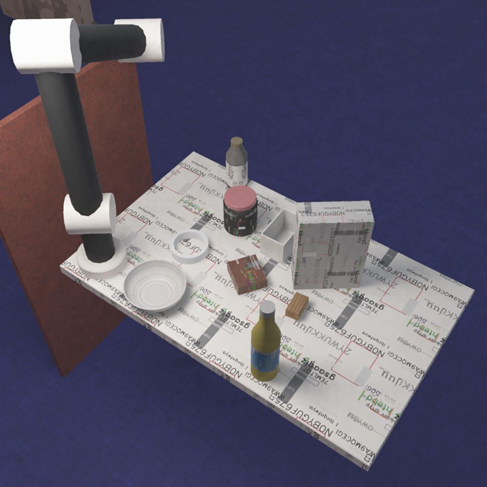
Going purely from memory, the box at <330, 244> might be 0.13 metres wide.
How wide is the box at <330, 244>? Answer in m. The true width of the box at <330, 244> is 0.17m.
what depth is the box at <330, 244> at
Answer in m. The z-distance from the camera to the box at <330, 244> is 1.39m.
